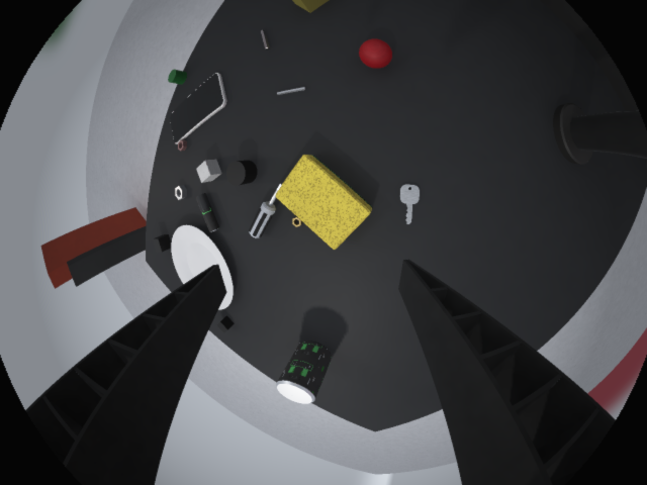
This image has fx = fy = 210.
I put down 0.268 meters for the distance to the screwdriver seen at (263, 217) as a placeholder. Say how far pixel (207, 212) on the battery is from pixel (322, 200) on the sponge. 0.221 meters
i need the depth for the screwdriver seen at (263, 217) 0.296 meters
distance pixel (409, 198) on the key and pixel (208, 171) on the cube 0.3 meters
